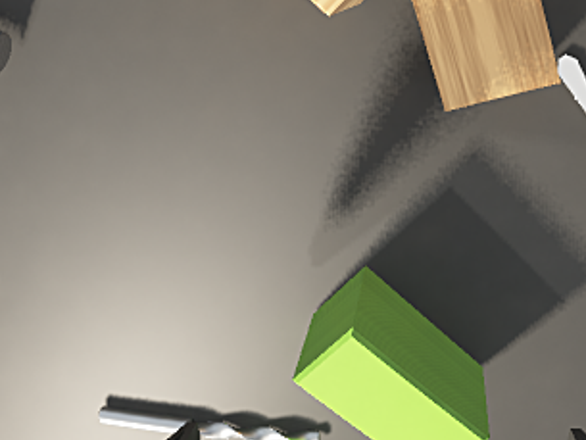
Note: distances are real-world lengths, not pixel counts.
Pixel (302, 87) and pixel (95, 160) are 0.073 meters apart.
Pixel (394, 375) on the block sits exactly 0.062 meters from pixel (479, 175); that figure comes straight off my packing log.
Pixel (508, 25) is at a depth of 0.125 meters.
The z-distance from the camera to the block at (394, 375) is 0.156 meters.
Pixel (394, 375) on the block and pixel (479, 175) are 0.062 meters apart.
